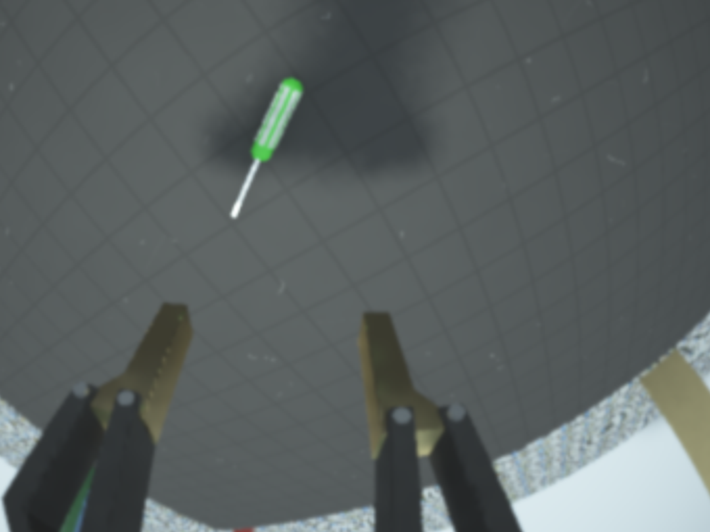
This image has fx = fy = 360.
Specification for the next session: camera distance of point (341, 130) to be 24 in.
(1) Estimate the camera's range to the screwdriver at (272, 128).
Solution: 7.4 in.
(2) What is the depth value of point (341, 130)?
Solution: 8.1 in.
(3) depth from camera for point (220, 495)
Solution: 18.3 in.
